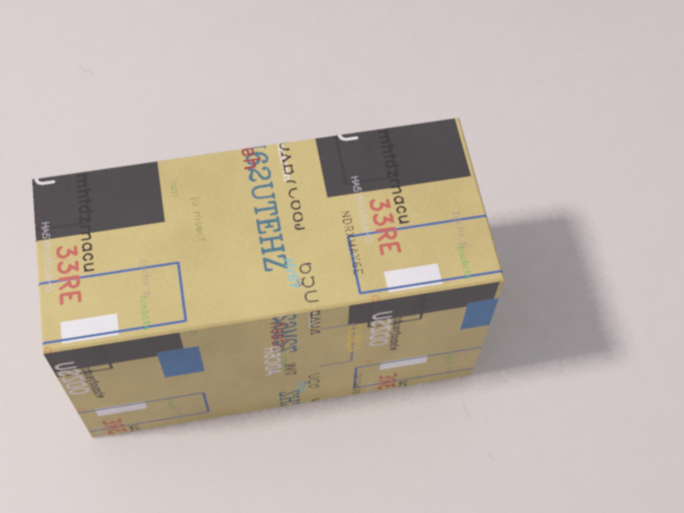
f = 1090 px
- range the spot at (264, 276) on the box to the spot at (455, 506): 12.8 centimetres
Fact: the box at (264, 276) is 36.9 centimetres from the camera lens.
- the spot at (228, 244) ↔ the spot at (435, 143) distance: 8.4 centimetres
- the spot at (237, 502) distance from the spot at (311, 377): 5.7 centimetres
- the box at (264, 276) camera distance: 36.9 centimetres
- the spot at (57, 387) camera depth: 44.4 centimetres
